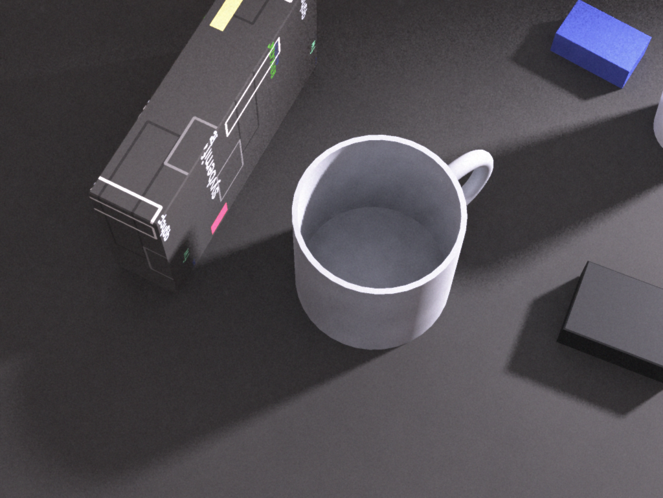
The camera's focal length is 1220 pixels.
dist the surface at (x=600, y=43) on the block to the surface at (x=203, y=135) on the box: 27.1 centimetres
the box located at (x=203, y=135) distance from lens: 64.8 centimetres
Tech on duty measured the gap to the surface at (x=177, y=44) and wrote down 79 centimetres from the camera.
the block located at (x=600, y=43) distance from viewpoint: 76.8 centimetres
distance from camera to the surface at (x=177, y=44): 79 centimetres
